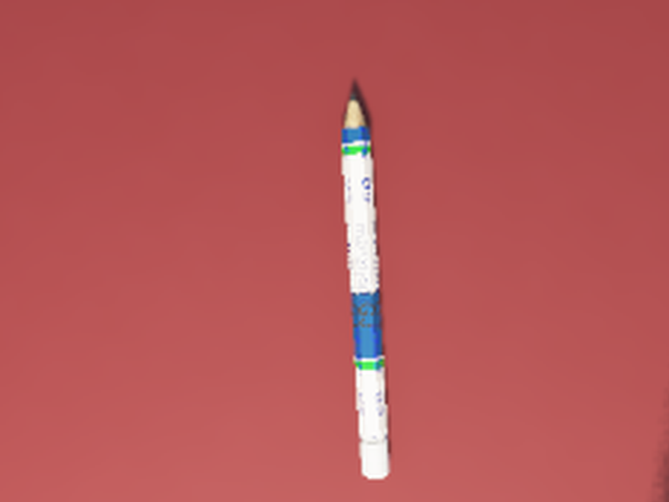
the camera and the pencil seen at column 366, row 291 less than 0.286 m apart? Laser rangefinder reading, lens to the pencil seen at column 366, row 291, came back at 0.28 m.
yes
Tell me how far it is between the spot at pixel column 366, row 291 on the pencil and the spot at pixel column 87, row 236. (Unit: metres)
approx. 0.098 m
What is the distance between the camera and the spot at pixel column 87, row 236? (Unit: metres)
approx. 0.294 m
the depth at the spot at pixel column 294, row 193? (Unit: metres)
approx. 0.289 m
